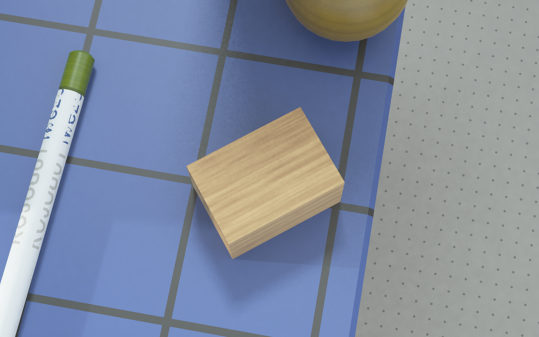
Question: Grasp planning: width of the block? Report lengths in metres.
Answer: 0.041 metres.

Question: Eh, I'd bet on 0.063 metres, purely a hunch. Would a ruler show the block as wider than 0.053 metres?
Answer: No.

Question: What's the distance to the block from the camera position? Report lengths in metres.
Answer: 0.284 metres.

